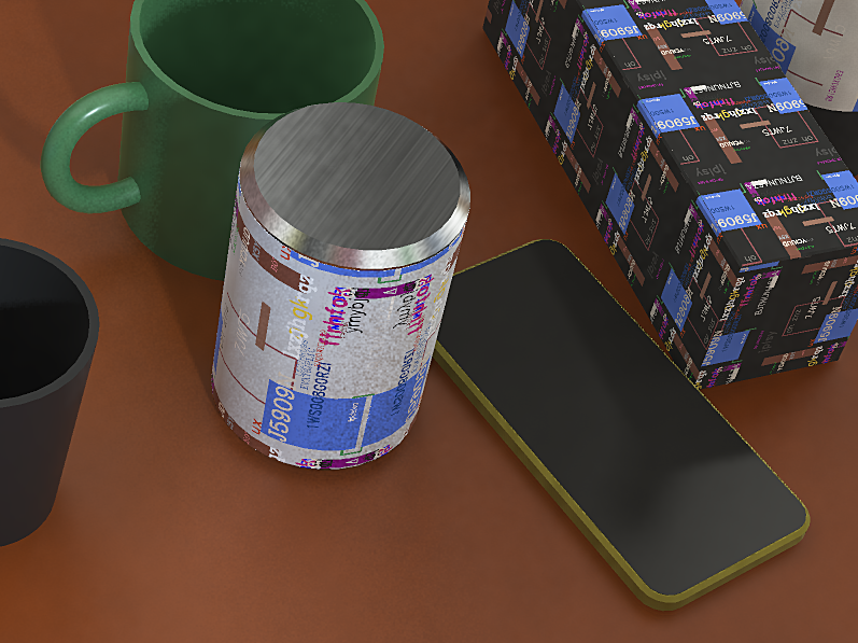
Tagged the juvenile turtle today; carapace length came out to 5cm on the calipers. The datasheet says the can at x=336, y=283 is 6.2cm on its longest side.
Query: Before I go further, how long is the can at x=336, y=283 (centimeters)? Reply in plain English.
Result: The overall length of the can at x=336, y=283 works out to 6.2 cm.
